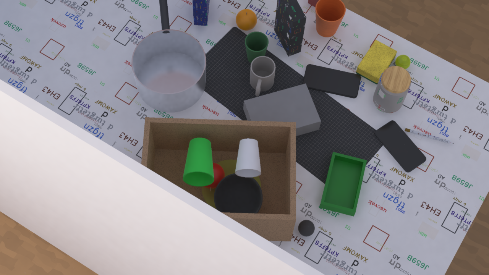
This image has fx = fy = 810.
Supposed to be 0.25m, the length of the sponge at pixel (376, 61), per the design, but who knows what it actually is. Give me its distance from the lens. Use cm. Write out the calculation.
Real span ≈ 11.5 cm
Endpoints: (365, 78), (387, 46)
Span in pixels = √((387 − 365)² + (78 − 46)²) = 39 px
Depth = focal length × real span / span in pixels = 810 × 11.5 / 39 = 238.8 cm
